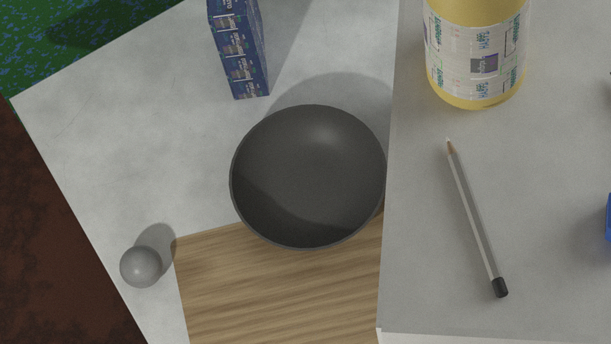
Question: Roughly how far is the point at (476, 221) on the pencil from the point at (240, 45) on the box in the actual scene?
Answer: Just about 58.7 cm.

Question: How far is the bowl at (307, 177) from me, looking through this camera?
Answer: 151.6 cm or so.

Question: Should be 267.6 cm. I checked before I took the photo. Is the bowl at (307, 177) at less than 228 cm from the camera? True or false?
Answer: False

